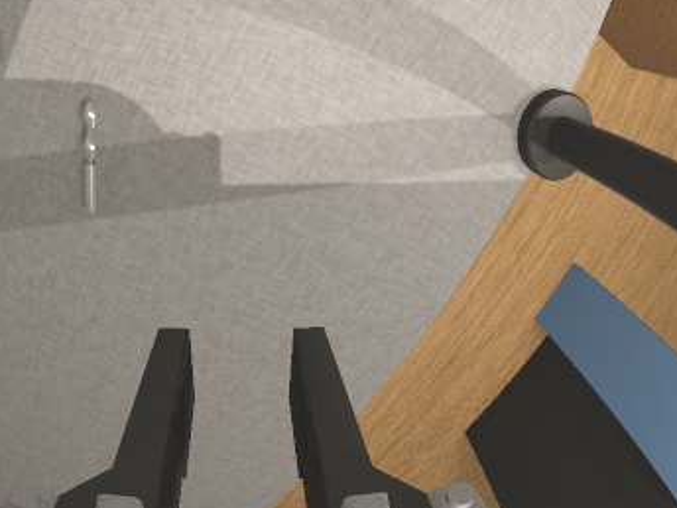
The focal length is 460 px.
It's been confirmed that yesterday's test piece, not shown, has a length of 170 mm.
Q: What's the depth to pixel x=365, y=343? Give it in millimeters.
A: Approx. 501 mm.
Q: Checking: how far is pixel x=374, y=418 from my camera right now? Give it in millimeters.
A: Approx. 1926 mm.
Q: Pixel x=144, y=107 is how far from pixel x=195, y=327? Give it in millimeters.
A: Approx. 226 mm.
